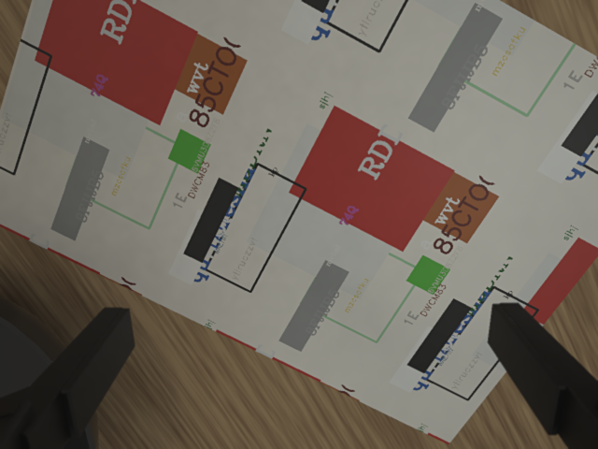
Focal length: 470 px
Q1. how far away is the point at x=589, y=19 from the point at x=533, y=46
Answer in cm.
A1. 2.4

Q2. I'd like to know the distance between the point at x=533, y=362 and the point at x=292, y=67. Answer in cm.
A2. 16.1

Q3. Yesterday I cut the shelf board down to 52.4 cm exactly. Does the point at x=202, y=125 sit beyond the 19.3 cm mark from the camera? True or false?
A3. true

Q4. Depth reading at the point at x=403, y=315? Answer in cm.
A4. 25

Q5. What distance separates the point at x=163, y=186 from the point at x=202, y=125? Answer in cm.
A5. 3.8

